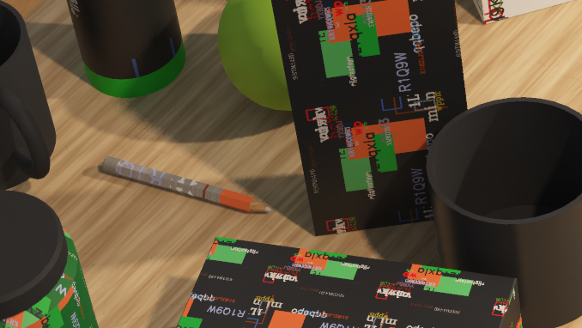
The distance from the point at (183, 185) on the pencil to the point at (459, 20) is 0.2 m.
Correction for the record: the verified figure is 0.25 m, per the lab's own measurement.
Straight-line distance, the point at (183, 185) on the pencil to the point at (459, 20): 0.25 m.
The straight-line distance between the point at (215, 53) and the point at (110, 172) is 0.14 m.
